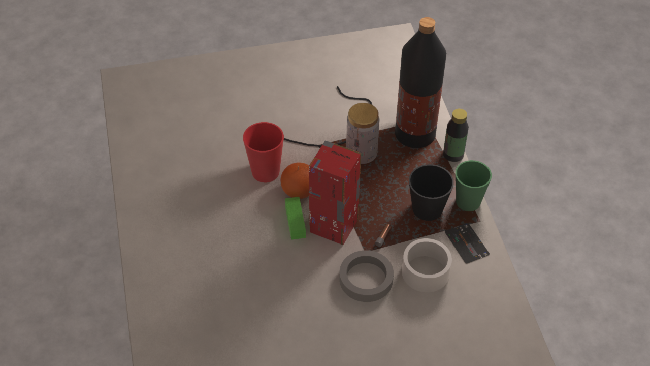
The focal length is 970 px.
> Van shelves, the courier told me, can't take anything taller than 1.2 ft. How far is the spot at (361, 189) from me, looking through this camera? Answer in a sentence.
Its depth is about 6.5 ft.
